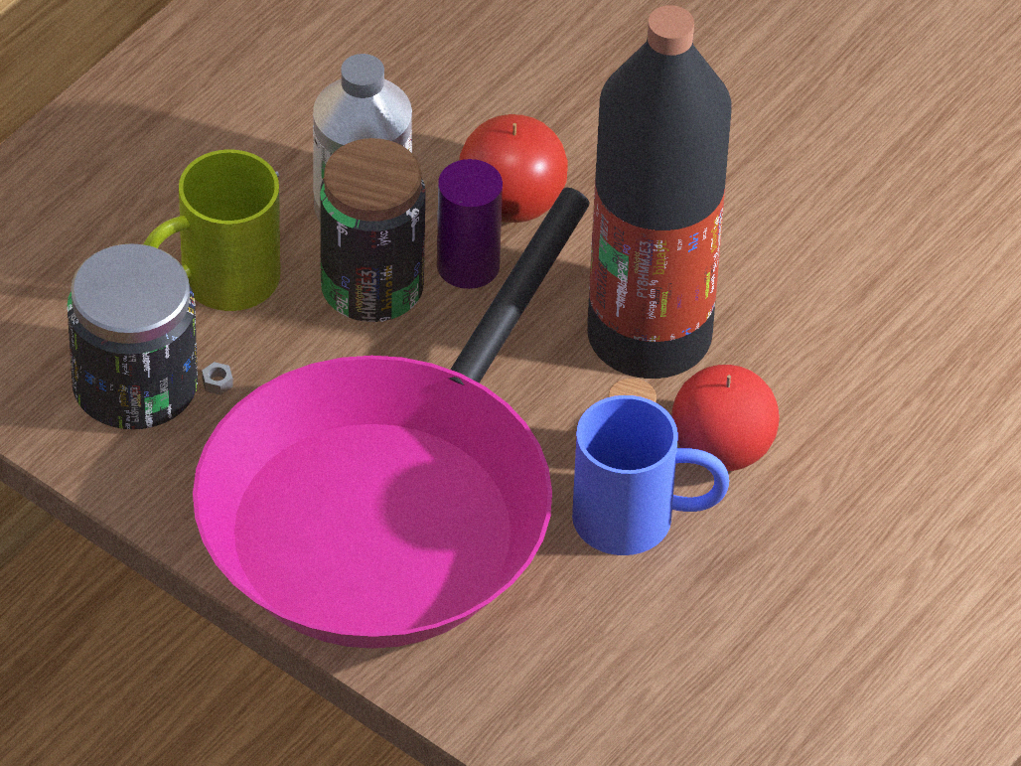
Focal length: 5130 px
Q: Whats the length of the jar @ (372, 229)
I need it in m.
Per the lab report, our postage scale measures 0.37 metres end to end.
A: roughly 0.13 metres
